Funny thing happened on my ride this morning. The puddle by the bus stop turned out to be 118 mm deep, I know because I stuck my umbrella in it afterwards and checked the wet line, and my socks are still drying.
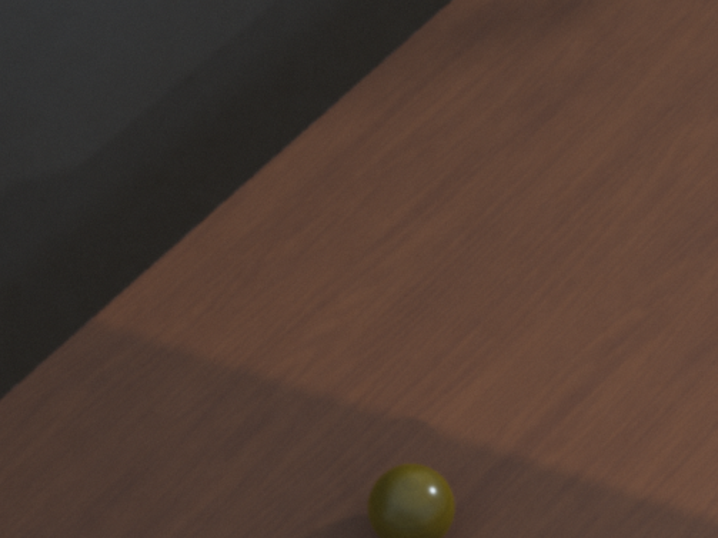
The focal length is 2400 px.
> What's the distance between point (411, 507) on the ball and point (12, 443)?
218 mm
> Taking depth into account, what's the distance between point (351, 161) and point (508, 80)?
108 mm
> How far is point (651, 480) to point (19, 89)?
474 mm
